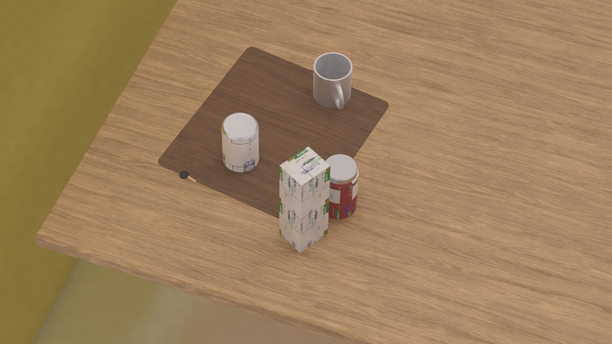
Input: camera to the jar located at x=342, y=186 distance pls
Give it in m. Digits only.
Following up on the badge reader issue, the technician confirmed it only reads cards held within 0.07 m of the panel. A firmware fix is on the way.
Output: 2.87
